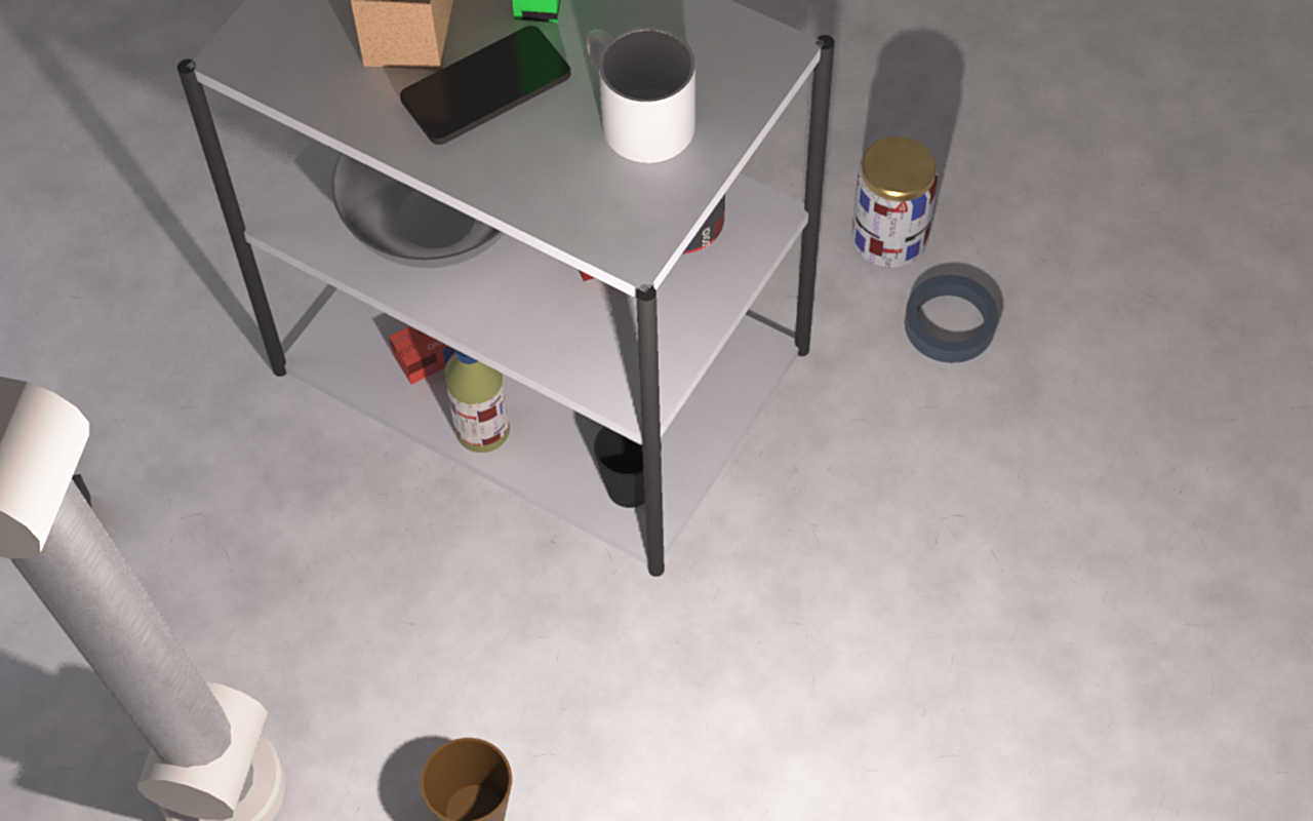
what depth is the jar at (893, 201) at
2.38 m.
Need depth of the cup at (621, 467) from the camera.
2.33 m.
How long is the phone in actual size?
0.14 m.
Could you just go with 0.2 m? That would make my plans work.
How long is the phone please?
0.14 m.
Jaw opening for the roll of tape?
0.1 m.
